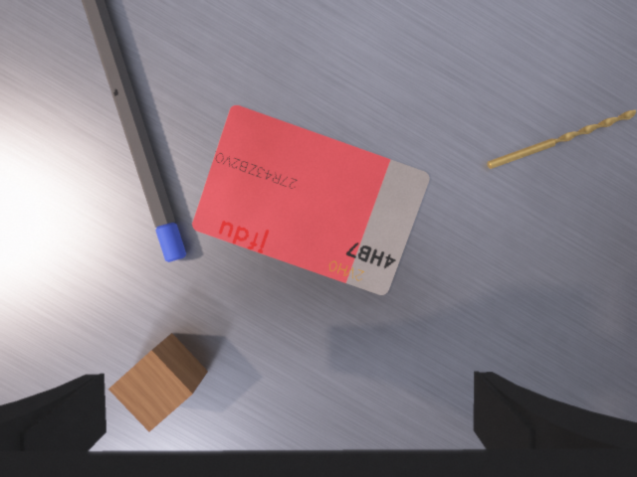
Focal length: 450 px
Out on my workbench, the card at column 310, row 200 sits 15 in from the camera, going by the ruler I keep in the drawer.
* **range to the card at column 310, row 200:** 15 in
